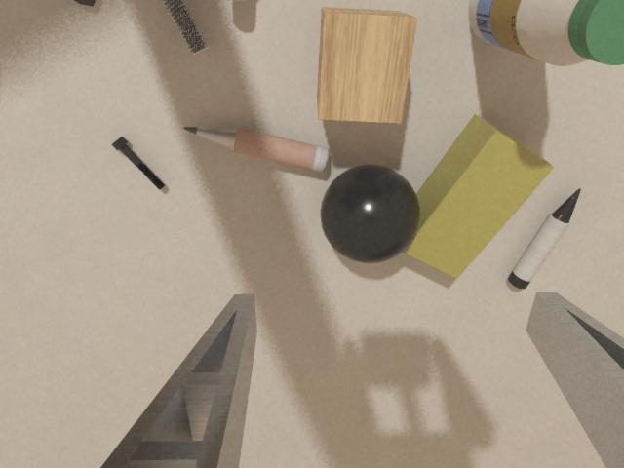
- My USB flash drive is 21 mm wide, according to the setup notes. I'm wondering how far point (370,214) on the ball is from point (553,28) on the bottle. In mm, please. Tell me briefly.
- ~128 mm
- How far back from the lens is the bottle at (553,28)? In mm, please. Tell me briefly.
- About 184 mm.
